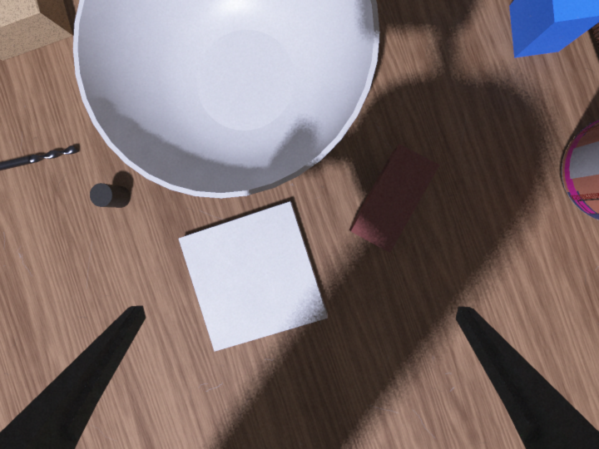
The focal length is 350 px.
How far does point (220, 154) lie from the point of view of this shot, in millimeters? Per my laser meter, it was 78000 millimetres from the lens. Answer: Roughly 260 millimetres. The 78000 millimetres figure must have the wrong number or unit.
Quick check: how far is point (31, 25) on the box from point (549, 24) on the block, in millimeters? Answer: 351 millimetres
